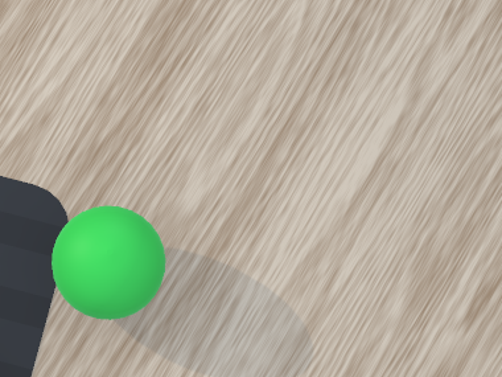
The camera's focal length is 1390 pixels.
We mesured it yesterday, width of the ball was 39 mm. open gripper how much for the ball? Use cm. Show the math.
Real size ≈ 3.9 cm (given)
There's nothing to calculate: the width is 3.9 cm.
